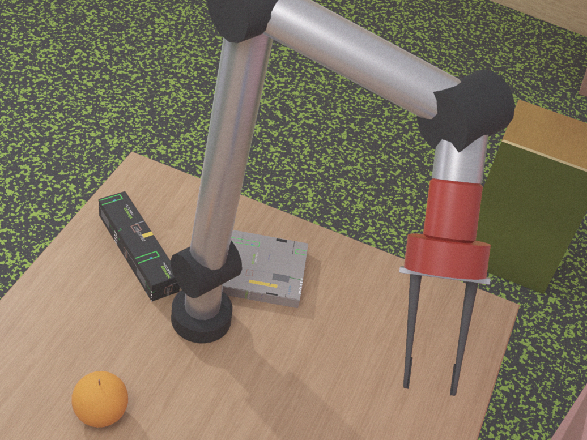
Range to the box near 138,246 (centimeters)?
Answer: About 135 cm from the camera.
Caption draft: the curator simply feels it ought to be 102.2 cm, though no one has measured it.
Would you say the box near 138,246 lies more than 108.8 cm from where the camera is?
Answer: Yes.
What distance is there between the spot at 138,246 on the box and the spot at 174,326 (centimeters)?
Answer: My estimate is 14.3 cm.
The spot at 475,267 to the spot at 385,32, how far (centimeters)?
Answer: Just about 238.4 cm.
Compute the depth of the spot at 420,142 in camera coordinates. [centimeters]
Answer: 276.8 cm or so.
